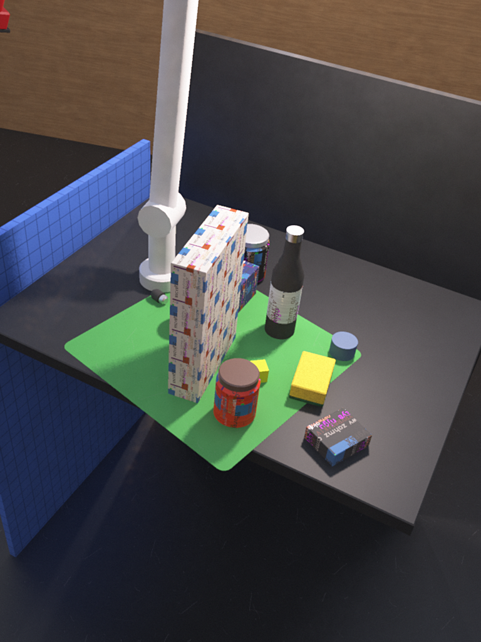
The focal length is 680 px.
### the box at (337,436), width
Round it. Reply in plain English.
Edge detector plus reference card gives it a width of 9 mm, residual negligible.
That 9 mm doesn't fit this picture. I'd estimate 9 cm.

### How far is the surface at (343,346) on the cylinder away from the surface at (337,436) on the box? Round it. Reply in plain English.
Roughly 22 cm.

